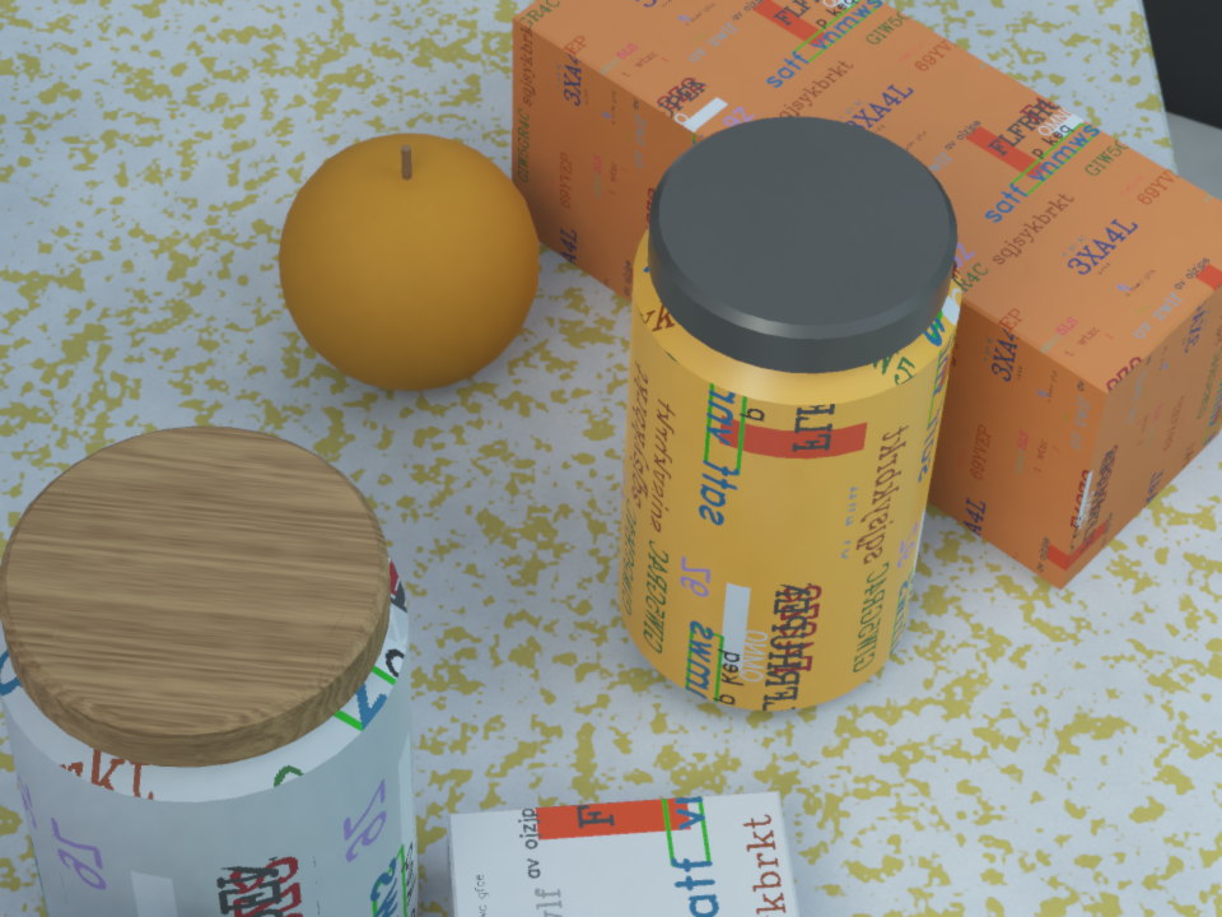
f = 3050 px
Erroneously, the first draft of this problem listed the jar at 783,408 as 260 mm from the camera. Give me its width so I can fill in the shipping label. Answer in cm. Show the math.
Distance ≈ 69.1 cm
Endpoints: (628, 386), (935, 439)
Size in the image = √((935 − 628)² + (439 − 386)²) = 312 px
Actual size = distance × size in the image / focal length = 69.1 × 312 / 3050 = 7.1 cm
